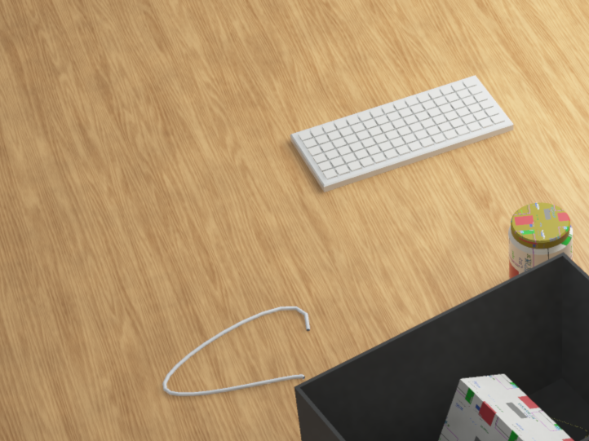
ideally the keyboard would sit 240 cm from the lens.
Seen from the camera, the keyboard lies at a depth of 288 cm.
